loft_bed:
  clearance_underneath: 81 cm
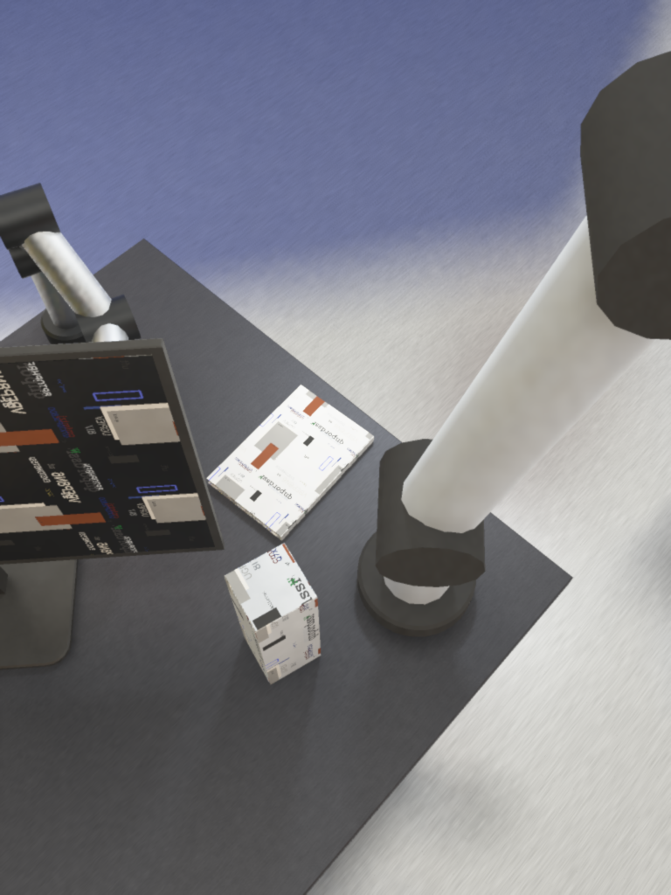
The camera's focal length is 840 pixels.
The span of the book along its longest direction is 19 cm.
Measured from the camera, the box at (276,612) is 81 cm away.
